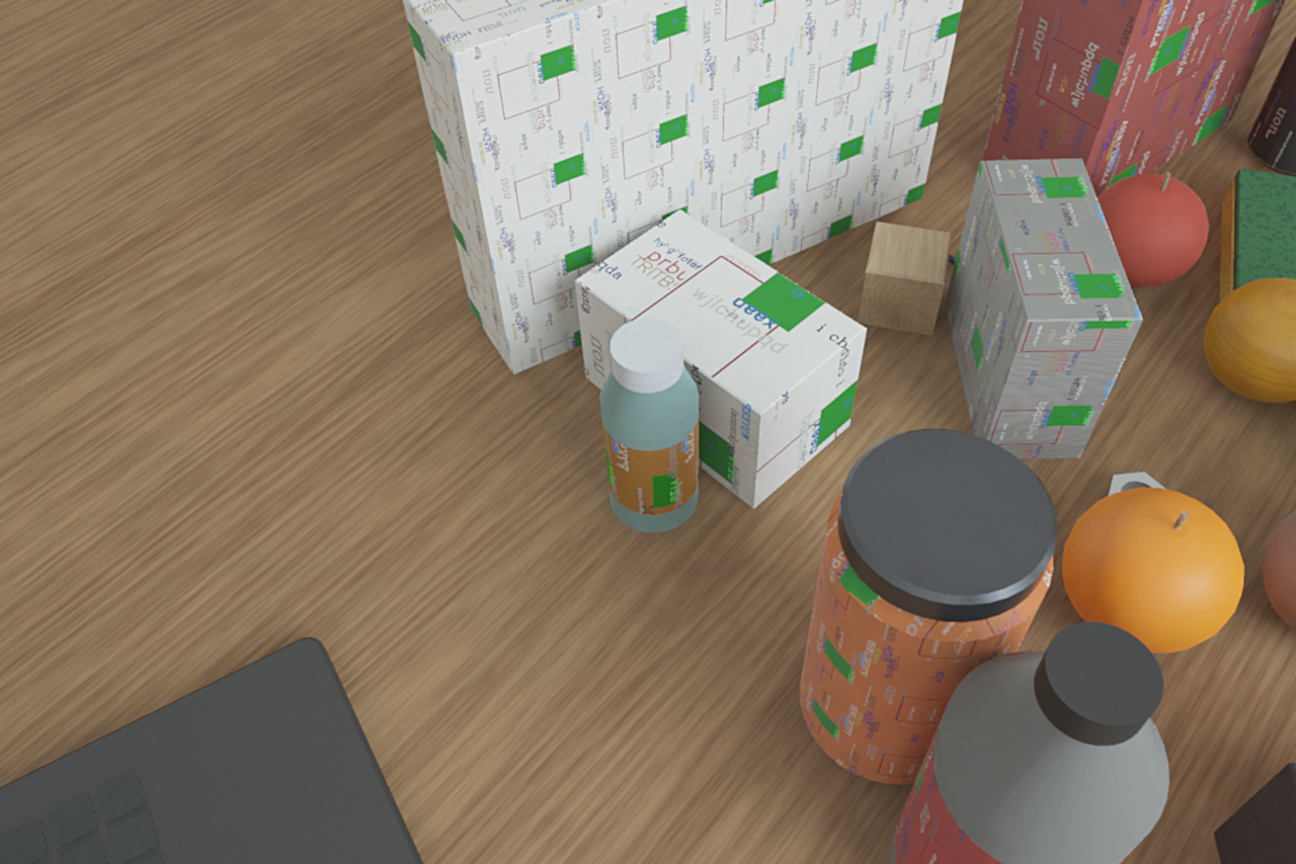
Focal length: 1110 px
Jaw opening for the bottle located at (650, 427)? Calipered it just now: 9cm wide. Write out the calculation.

Real size = 9.0 cm (your figure)
So the width is 9.0 cm.
